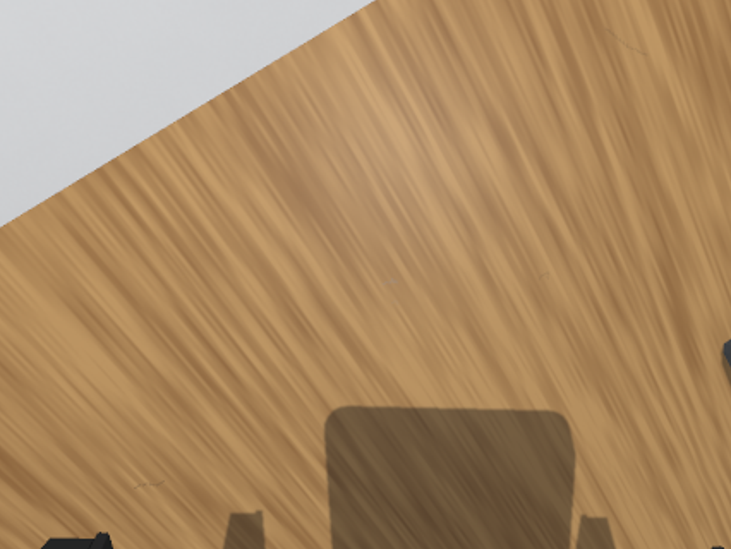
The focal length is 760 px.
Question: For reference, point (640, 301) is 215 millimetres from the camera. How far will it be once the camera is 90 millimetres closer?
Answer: 125 millimetres

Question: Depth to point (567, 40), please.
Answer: Approximately 182 millimetres

